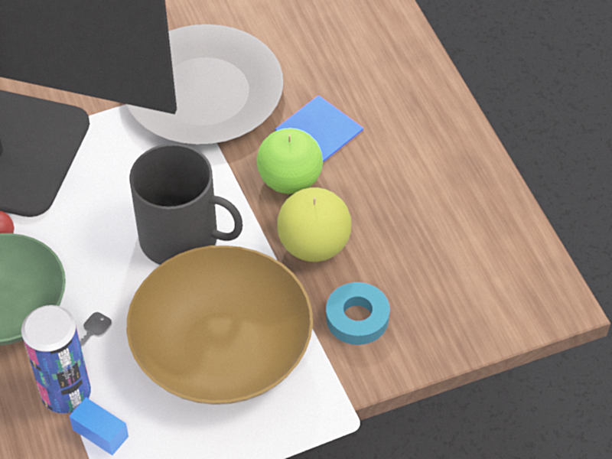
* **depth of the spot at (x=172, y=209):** 1.51 metres
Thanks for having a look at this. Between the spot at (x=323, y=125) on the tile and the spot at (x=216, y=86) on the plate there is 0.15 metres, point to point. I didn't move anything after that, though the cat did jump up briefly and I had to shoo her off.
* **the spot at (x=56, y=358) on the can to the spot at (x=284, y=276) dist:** 0.28 metres
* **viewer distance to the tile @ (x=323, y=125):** 1.76 metres
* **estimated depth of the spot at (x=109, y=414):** 1.49 metres
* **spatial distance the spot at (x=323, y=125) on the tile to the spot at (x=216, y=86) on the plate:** 0.15 metres
